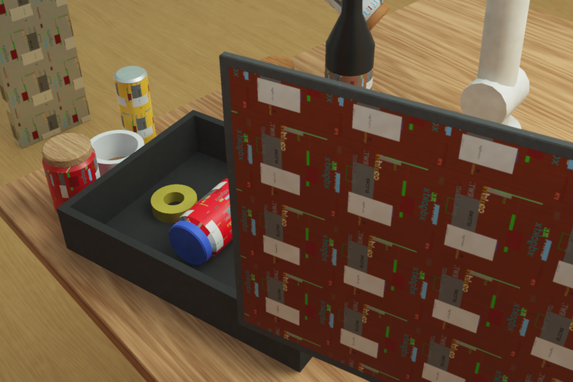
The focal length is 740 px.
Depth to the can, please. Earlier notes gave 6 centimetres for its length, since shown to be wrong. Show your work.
True span ≈ 11.6 cm
Edges: (128, 66), (140, 135)
Span in the image = √((140 - 128)² + (135 - 66)²) = 70 px
Depth = focal length × true span / span in the image = 740 × 11.6 / 70 = 122.6 cm
